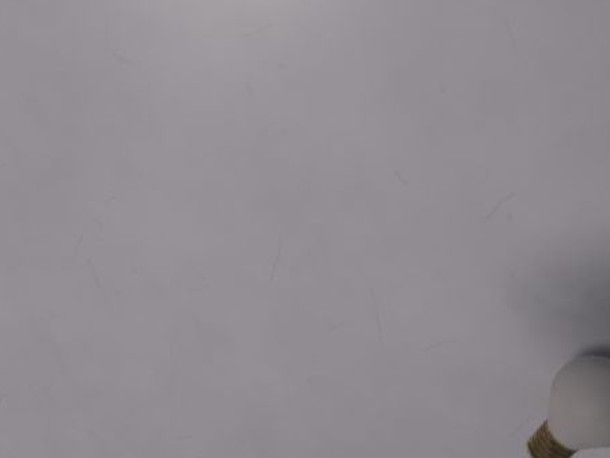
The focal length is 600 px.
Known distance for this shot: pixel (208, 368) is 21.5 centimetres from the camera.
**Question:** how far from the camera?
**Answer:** The camera is 21.5 centimetres from pixel (208, 368).

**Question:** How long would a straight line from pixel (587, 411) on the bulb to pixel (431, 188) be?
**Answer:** I get 6.9 centimetres.

